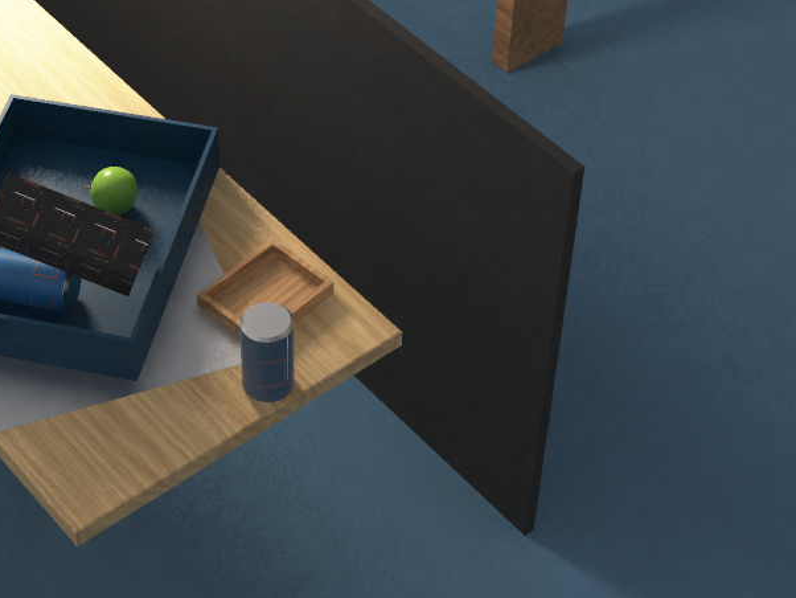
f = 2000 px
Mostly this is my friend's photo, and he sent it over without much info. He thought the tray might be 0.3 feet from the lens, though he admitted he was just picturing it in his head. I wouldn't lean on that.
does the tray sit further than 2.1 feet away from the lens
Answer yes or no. Yes
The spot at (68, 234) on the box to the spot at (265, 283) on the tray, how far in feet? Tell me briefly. Somewhere around 0.9 feet.
